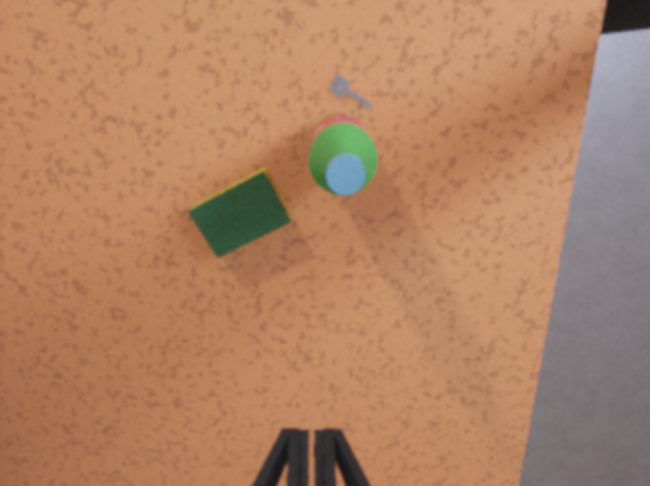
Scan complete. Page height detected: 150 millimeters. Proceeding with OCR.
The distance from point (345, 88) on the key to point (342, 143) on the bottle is 165 millimeters.
